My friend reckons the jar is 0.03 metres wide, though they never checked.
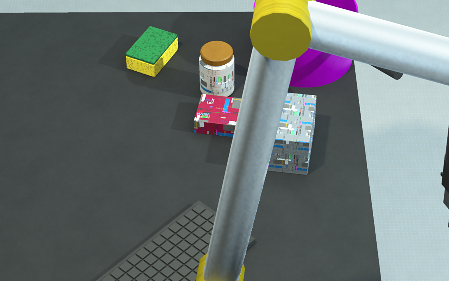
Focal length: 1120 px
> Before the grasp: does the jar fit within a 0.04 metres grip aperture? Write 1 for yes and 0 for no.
0
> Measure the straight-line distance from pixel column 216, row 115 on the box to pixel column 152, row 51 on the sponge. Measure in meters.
0.22 metres
